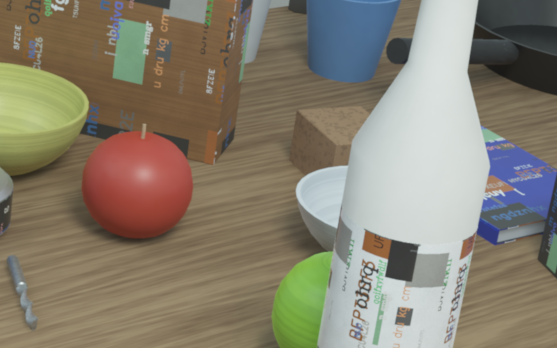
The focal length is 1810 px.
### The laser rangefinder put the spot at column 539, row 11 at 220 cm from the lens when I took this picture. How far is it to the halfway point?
110 cm

